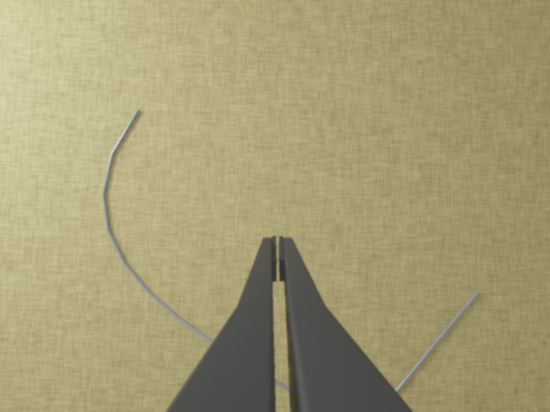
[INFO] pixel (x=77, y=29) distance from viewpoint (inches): 17.3
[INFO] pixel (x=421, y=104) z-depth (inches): 16.9
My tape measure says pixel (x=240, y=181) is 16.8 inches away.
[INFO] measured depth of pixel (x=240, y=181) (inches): 16.8
